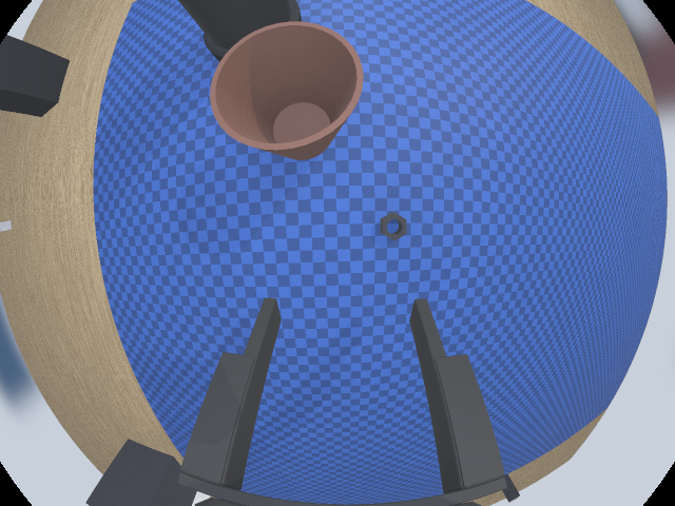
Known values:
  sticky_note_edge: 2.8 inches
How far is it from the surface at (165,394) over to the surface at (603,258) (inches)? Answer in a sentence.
I'd say 25.6 inches.
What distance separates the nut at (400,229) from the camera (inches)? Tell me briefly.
Roughly 7.5 inches.
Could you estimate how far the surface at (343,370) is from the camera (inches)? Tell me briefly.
Roughly 8.8 inches from the viewpoint.
